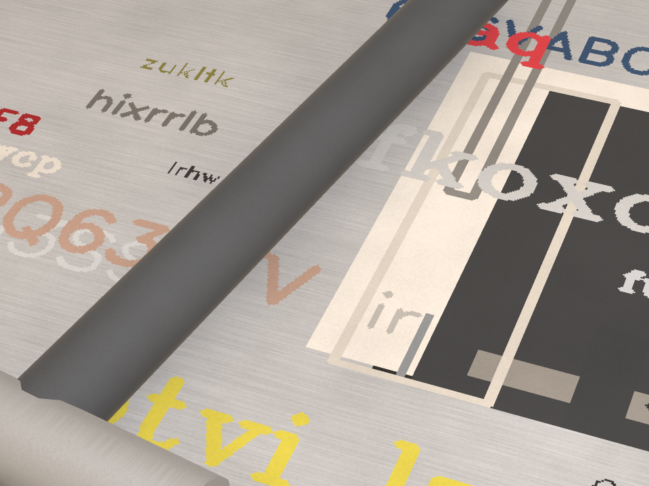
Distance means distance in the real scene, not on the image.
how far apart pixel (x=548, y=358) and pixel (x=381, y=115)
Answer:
0.103 metres.
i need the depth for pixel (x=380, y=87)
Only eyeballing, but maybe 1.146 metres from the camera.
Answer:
0.524 metres.
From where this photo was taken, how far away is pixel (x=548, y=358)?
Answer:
0.466 metres.
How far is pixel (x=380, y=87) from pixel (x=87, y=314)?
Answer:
0.133 metres.
